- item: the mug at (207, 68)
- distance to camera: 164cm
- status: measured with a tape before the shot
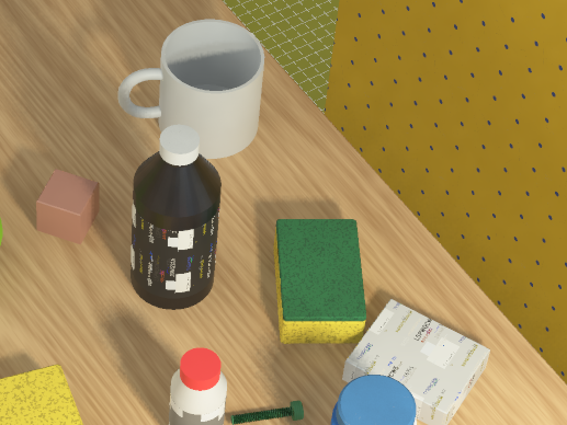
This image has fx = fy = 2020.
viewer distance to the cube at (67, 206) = 152cm
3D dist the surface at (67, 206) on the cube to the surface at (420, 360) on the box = 29cm
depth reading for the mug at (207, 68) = 164cm
